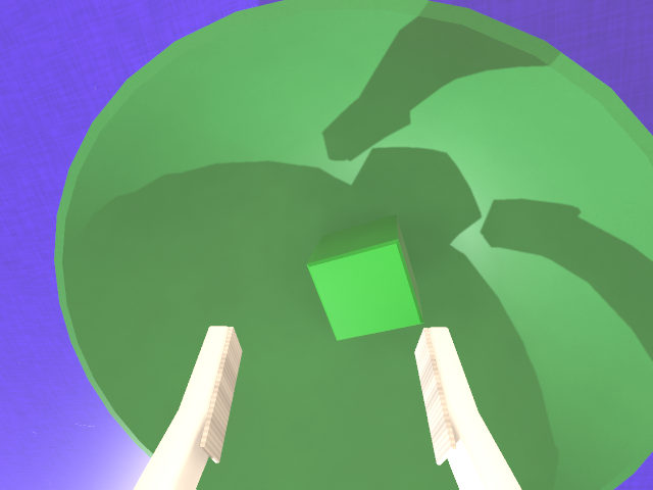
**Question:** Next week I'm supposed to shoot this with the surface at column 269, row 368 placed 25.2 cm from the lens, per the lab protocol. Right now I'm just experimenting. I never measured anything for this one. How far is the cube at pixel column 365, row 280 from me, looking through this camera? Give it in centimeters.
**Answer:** 13.1 cm.

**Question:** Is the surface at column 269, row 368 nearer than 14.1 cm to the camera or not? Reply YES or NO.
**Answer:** NO.

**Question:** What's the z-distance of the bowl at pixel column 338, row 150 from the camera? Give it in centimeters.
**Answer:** 14.3 cm.

